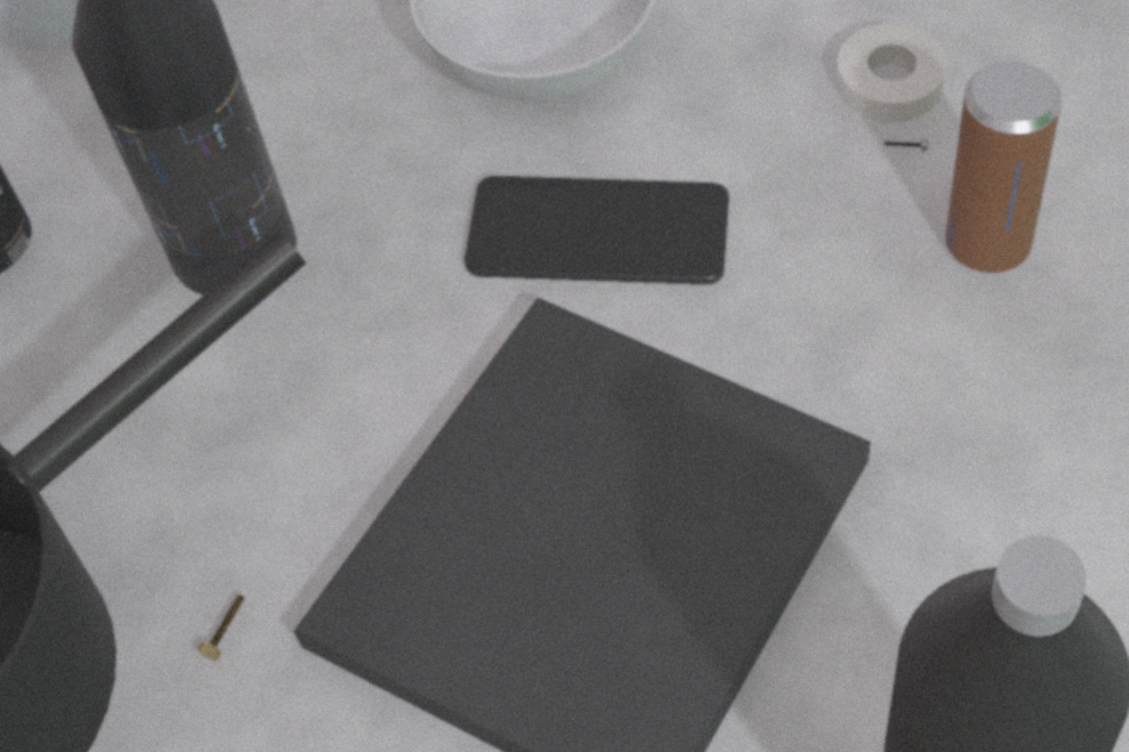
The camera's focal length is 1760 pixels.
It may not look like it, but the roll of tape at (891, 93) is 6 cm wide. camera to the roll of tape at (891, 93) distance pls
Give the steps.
True size = 6.0 cm (as stated)
Edges: (837, 73), (944, 73)
Size in pixels = 944 - 837 = 107 px
Depth = focal length · true size / size in pixels = 1760 · 6.0 / 107 = 98.7 cm
